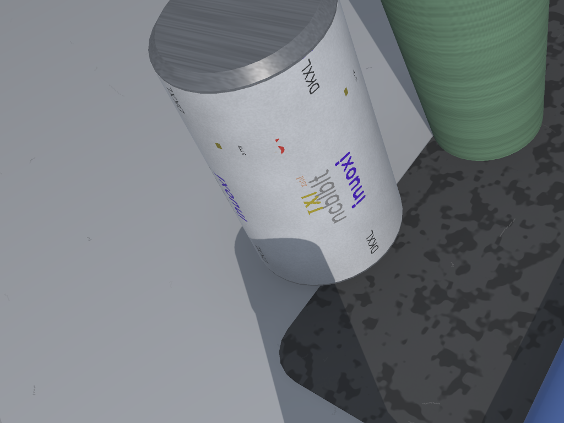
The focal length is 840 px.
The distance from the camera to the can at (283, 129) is 27.3 centimeters.
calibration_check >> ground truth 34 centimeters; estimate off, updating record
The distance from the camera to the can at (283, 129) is 34 centimeters.
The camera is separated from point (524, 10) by 37 centimeters.
